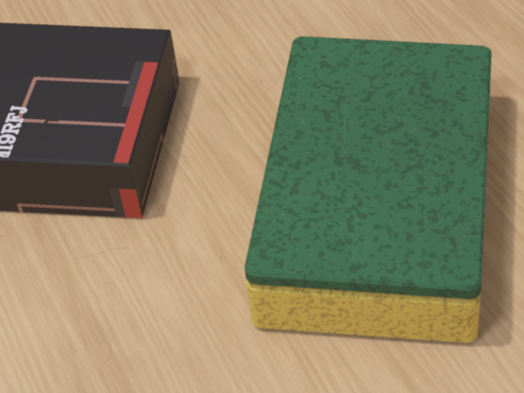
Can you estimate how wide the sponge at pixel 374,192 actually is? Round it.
Approx. 0.07 m.

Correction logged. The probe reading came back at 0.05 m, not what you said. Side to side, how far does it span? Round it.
0.05 m.

